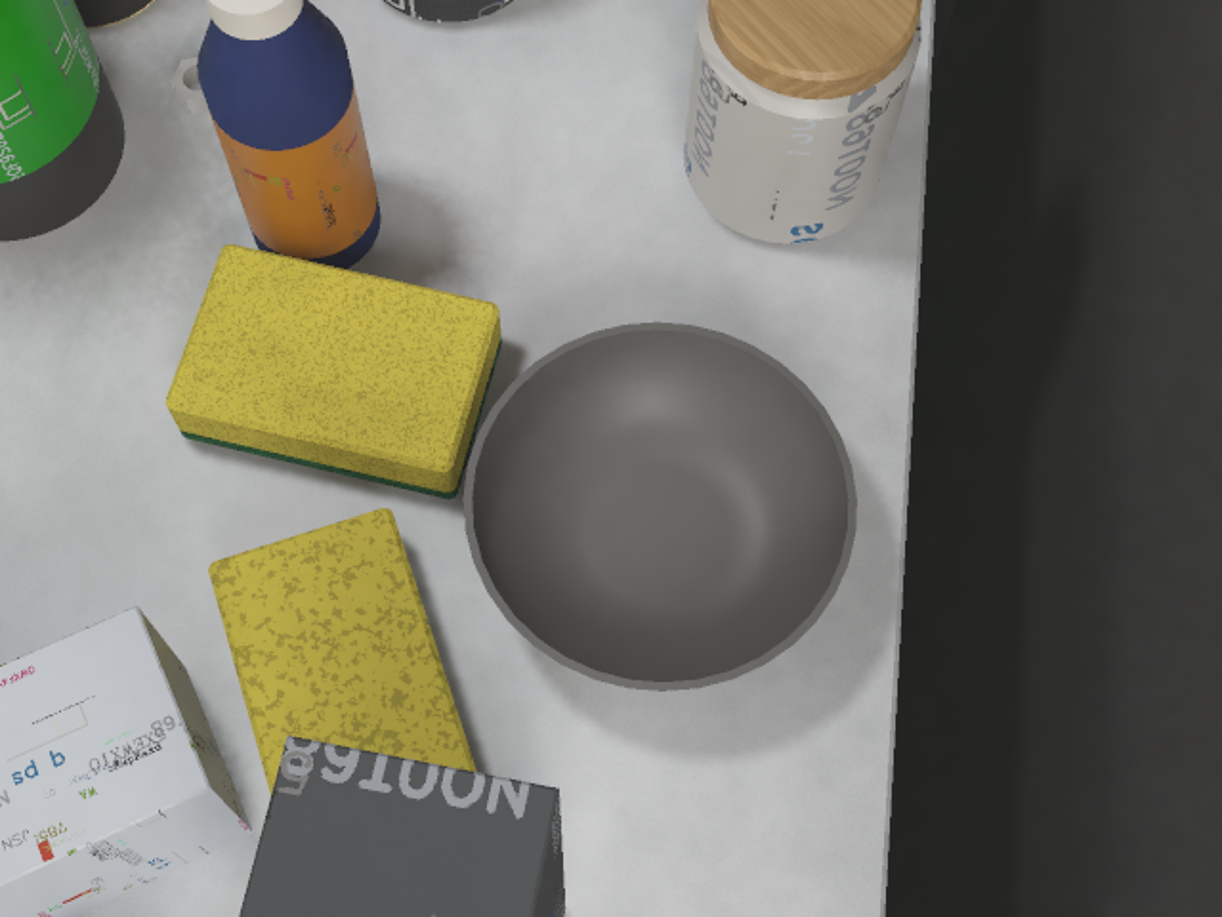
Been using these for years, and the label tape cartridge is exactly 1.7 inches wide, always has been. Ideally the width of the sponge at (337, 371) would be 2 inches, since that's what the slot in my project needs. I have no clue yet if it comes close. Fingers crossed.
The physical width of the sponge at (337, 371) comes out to 3 inches.
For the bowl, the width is 5 inches.
